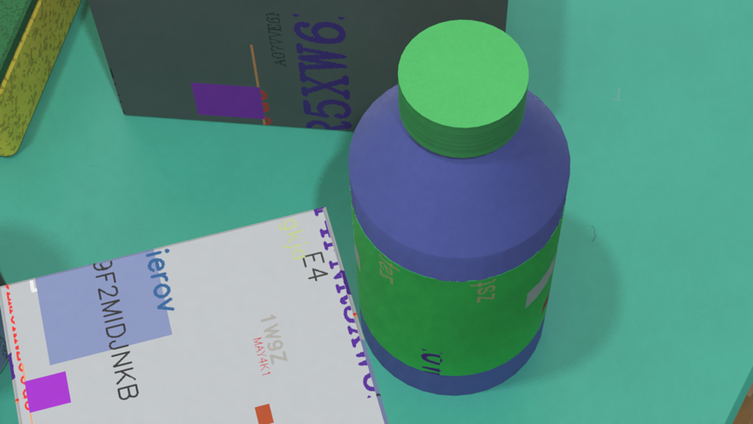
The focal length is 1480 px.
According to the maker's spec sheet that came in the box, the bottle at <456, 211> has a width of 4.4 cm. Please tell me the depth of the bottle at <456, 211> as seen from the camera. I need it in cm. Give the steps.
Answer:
True size: about 4.4 cm (from the question)
Edges: (352, 214), (565, 200)
Size in pixels = sqrt((565 - 352)^2 + (214 - 200)^2) = 213 px
Depth = focal length * true size / size in pixels = 1480 * 4.4 / 213 = 30.6 cm
